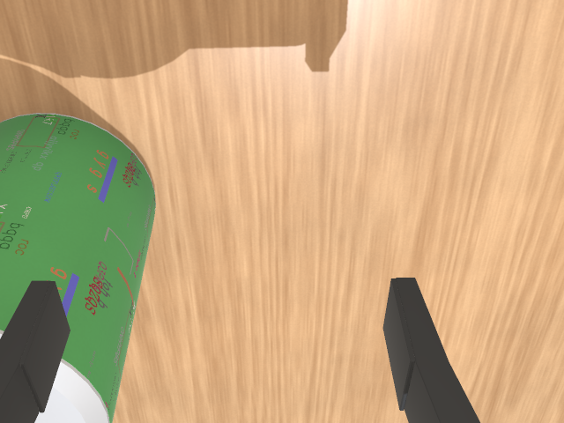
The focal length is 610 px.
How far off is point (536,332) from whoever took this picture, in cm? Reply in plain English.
Somewhere near 30.4 cm.
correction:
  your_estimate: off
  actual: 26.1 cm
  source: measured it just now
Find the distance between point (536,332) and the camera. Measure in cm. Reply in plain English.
The camera is 26.1 cm from point (536,332).
